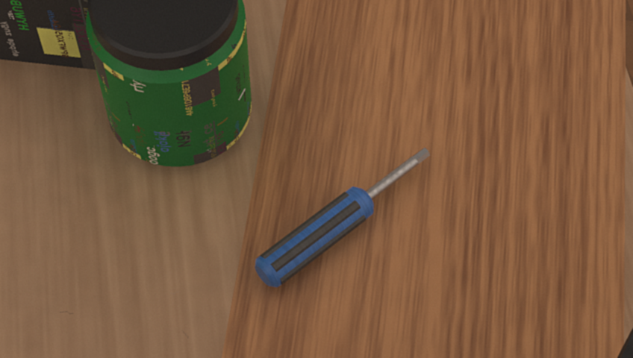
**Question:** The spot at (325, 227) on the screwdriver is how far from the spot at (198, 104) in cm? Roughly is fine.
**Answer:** 10 centimeters

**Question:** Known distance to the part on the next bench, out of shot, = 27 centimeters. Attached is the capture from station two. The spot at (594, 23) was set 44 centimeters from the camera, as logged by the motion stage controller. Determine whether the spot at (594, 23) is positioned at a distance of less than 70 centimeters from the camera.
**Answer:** Yes

